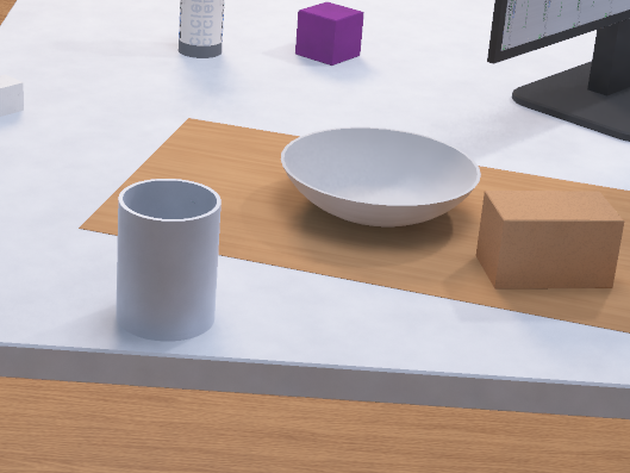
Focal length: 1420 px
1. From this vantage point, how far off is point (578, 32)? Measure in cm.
145.4 cm
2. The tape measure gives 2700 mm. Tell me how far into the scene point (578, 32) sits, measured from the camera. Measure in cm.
270 cm
